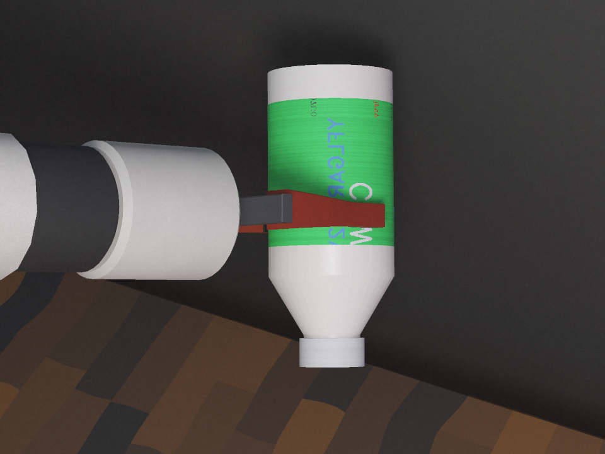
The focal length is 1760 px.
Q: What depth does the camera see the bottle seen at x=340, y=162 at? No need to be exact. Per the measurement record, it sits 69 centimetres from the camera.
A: No need to estimate: it's 69 centimetres.
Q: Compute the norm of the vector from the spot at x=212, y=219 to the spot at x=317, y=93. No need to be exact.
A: Straight line: 8 centimetres.
